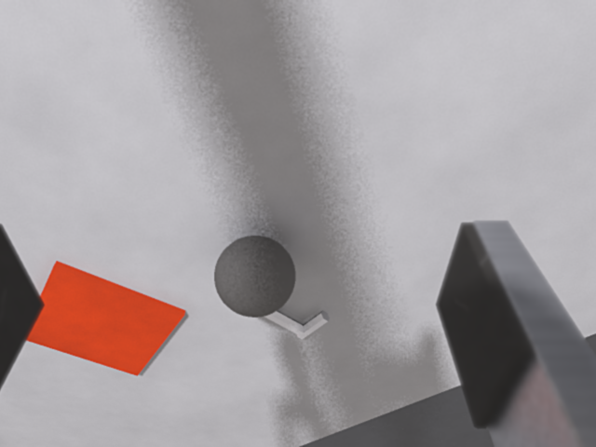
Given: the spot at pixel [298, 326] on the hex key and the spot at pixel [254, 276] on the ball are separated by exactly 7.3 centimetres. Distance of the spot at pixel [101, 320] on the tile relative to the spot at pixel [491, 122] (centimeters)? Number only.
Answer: 20.9
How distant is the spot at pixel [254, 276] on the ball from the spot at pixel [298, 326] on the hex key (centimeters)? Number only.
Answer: 7.3
